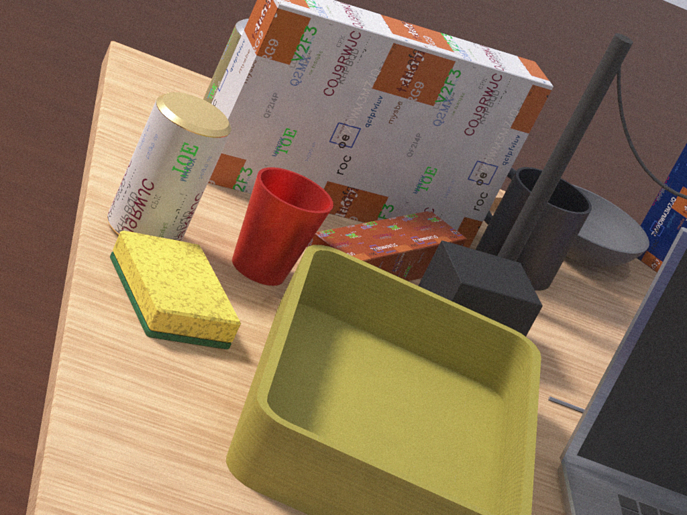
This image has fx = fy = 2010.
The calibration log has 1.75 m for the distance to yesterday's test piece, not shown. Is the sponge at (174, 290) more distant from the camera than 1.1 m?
yes
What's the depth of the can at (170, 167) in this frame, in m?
1.63
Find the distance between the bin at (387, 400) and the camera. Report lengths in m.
1.61
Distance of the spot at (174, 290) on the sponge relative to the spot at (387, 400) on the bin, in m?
0.19
